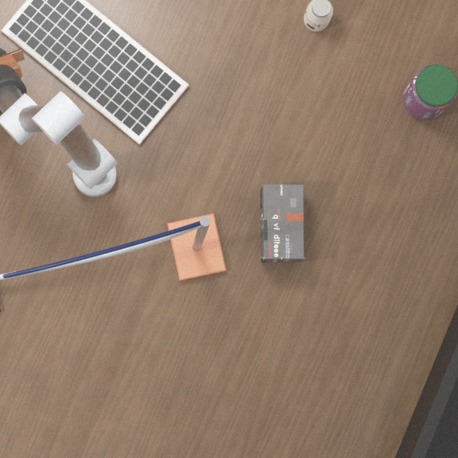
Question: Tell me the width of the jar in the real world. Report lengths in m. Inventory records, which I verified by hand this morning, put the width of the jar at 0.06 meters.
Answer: 0.06 meters

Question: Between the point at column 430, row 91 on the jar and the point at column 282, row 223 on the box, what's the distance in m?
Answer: 0.27 meters

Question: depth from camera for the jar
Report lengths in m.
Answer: 2.45 meters

